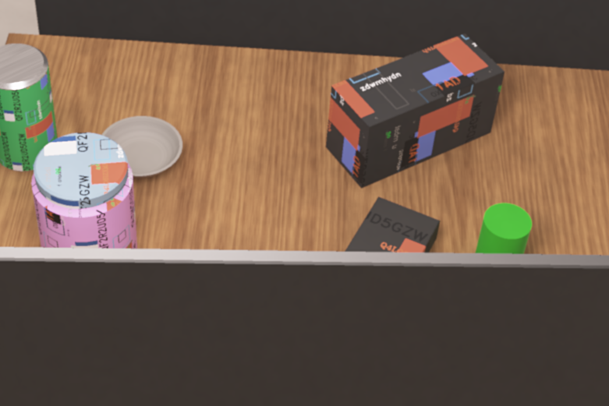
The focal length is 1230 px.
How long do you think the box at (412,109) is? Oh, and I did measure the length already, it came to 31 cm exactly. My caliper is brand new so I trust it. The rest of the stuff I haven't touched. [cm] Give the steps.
Actual size ≈ 31.0 cm (your figure)
There's nothing to calculate: the length is 31.0 cm.
